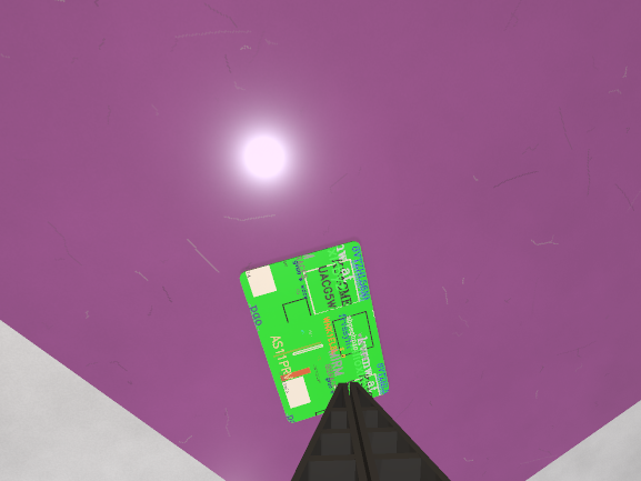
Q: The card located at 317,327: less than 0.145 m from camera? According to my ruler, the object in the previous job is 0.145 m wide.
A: no
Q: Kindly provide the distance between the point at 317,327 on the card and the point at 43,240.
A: 0.115 m
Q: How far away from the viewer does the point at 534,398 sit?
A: 0.211 m
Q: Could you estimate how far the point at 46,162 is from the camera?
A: 0.133 m
